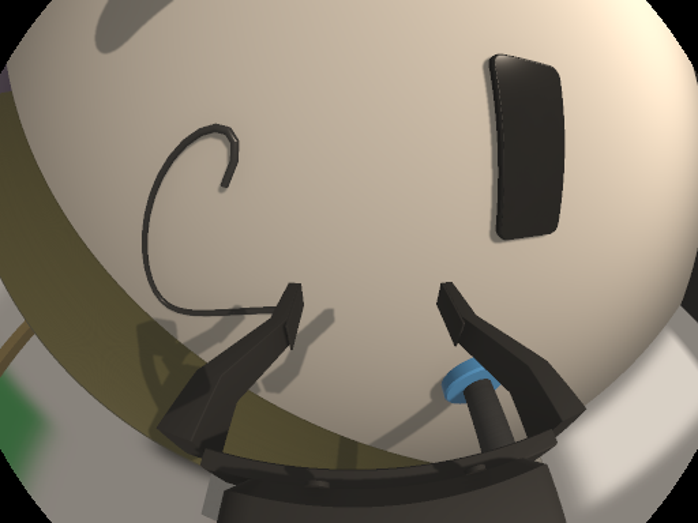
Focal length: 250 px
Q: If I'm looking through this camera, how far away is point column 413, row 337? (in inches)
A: 9.3
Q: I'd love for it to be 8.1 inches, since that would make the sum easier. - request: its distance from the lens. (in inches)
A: 9.3
